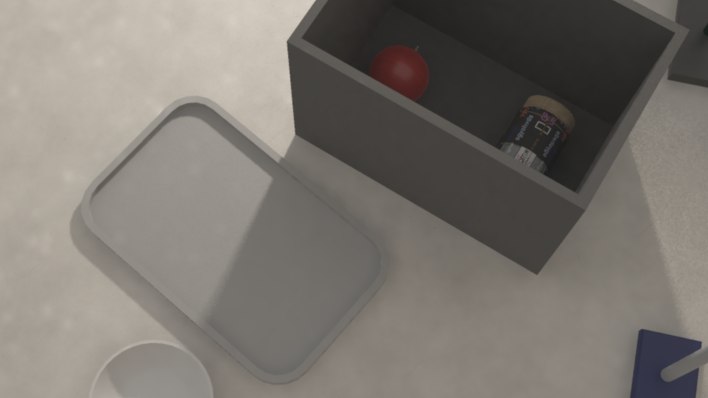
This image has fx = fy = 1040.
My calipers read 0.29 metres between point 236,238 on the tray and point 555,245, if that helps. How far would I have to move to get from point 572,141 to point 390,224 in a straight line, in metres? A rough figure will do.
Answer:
About 0.19 metres
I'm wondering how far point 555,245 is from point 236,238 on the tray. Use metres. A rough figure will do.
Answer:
0.29 metres
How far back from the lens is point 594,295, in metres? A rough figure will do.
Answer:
About 0.95 metres
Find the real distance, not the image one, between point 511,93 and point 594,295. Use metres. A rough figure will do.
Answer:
About 0.21 metres
